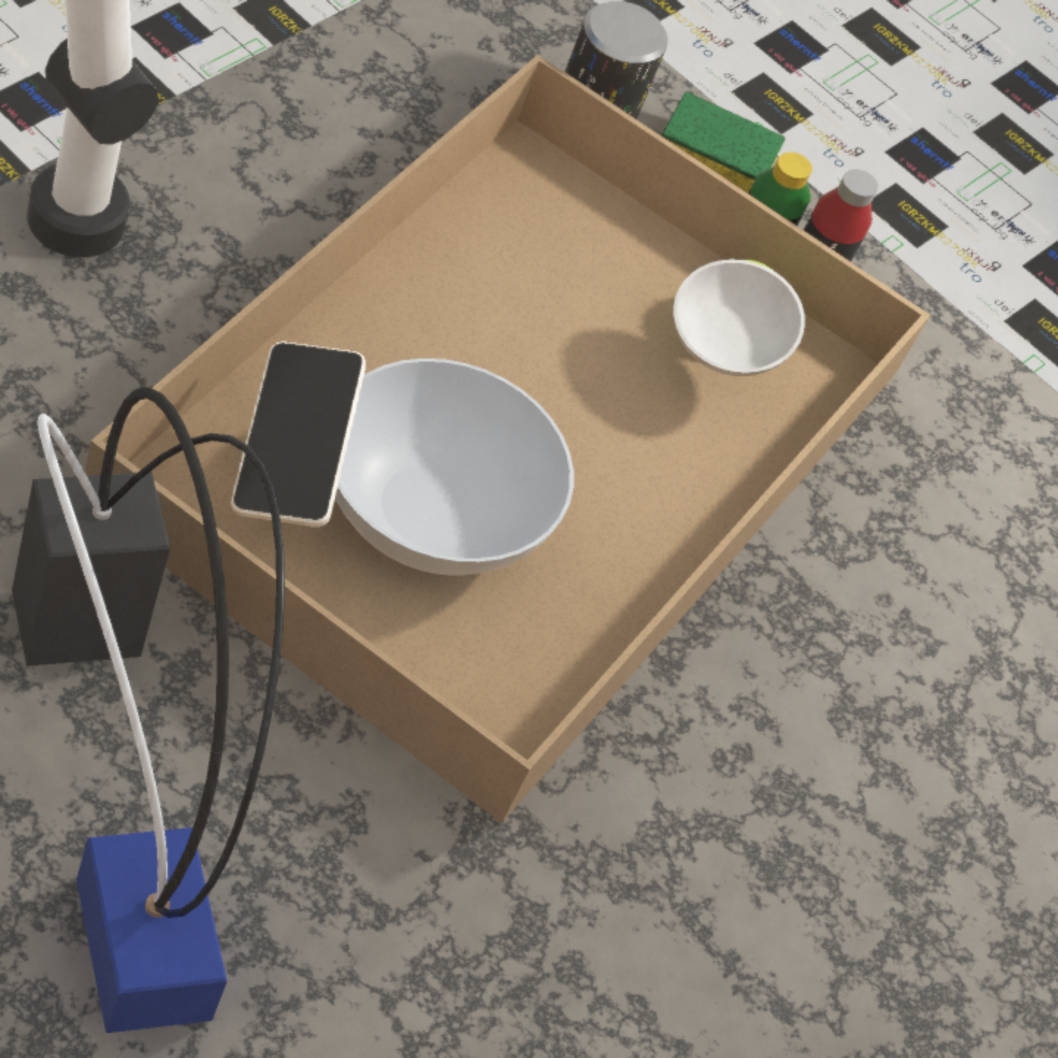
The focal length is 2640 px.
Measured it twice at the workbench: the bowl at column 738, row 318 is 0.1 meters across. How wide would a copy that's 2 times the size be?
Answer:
0.2 meters.
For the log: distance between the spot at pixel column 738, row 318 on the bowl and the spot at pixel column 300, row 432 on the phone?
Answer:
0.4 meters.
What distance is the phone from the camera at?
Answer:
1.94 meters.
